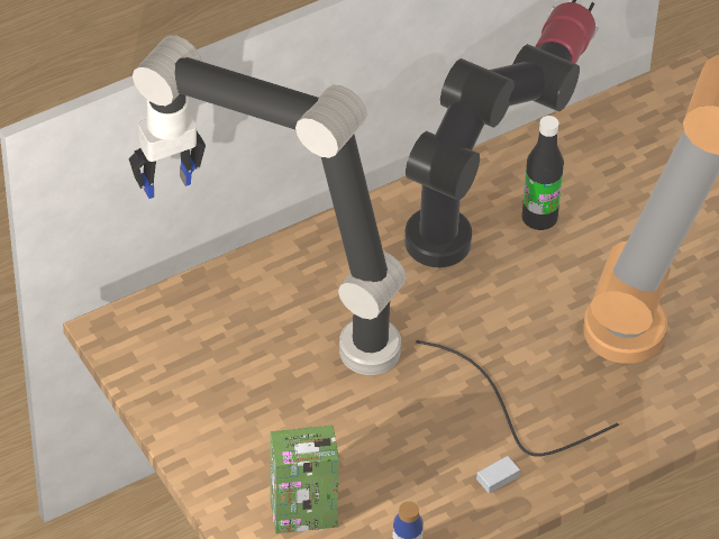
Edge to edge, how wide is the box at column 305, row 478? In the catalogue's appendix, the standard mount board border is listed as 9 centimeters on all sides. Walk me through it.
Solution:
Distance ≈ 458.4 cm
Endpoints: (270, 479), (337, 478)
Size in the image = √((337 - 270)² + (479 - 478)²) = 67 px
Focal length ≈ 3080 px
Physical size = distance × size in the image / focal length = 458.4 × 67 / 3080 = 10.0 cm
